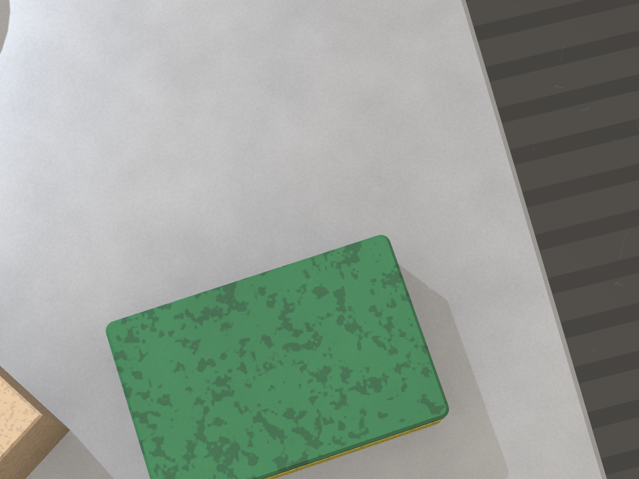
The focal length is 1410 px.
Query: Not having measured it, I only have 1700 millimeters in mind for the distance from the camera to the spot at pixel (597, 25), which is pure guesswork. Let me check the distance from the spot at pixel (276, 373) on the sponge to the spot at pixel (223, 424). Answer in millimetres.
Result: 23
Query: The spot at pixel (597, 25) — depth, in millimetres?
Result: 1402
